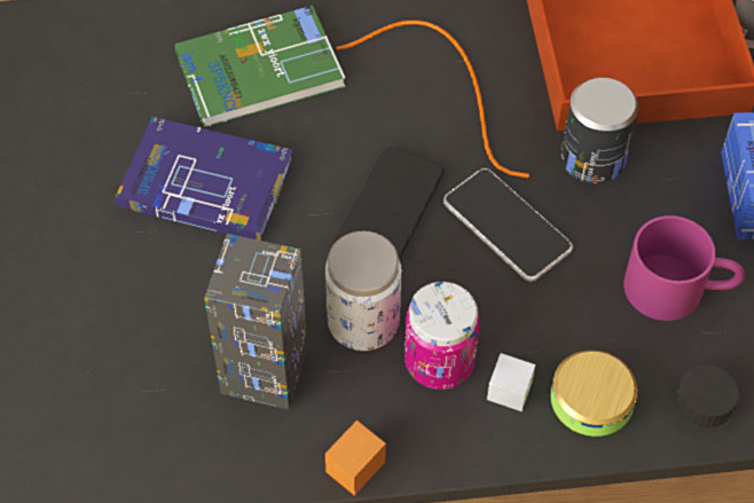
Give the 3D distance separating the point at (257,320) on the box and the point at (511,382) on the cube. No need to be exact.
0.3 meters
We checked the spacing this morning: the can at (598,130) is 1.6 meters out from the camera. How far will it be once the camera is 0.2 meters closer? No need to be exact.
1.4 meters
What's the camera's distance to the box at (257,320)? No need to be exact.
1.4 meters
